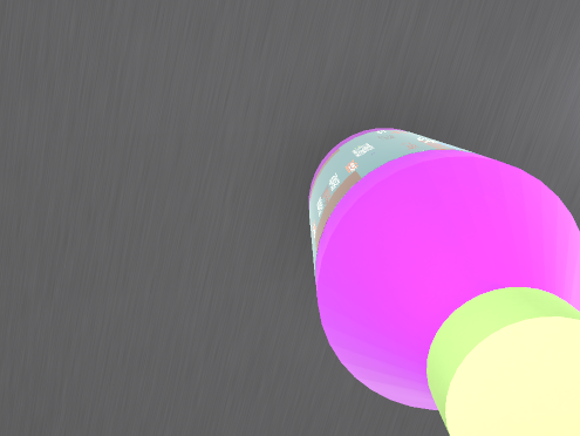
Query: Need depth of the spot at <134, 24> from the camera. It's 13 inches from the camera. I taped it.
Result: 13 inches
